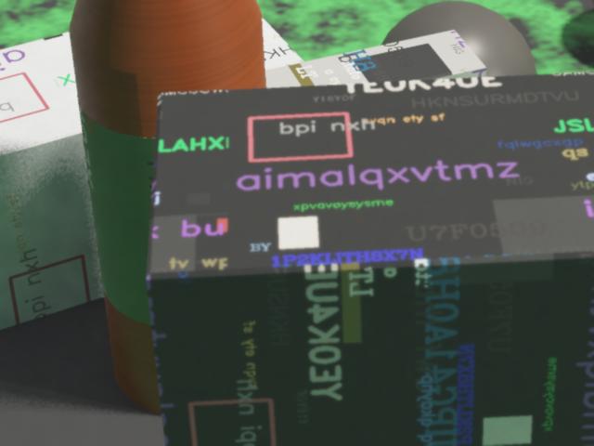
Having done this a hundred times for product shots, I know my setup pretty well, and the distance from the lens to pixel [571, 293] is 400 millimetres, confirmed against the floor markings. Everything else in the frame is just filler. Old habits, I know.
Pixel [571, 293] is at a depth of 400 millimetres.
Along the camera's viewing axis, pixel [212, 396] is 415 millimetres out.
